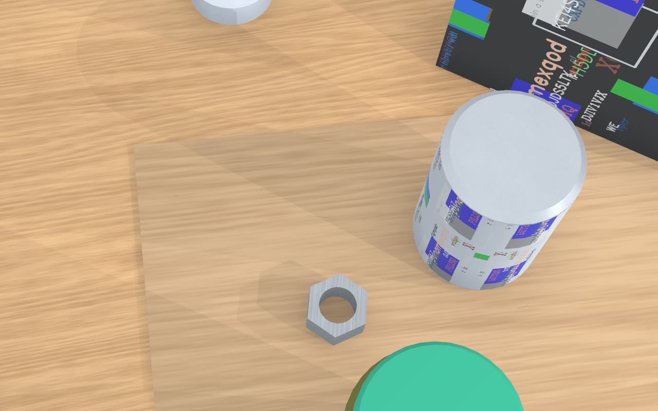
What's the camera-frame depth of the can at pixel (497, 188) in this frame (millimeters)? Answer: 537 millimetres
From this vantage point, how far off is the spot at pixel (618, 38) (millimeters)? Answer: 586 millimetres
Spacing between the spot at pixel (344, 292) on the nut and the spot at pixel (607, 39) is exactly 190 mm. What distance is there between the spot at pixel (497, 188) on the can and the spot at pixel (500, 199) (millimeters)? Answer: 6 millimetres
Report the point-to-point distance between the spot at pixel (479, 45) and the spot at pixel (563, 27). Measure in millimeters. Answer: 60 millimetres
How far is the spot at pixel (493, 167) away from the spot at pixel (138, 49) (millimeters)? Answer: 245 millimetres
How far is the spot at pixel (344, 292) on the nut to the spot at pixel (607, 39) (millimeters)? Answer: 190 millimetres
